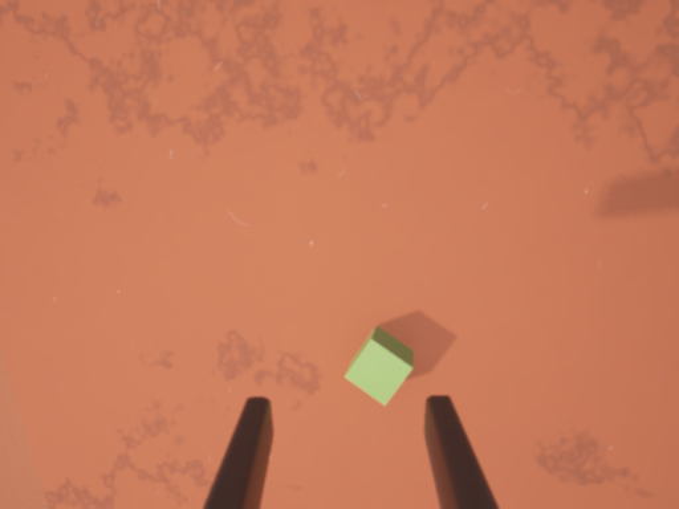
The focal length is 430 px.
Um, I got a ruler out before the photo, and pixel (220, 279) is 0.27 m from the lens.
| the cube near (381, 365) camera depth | 0.229 m |
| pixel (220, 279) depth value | 0.27 m |
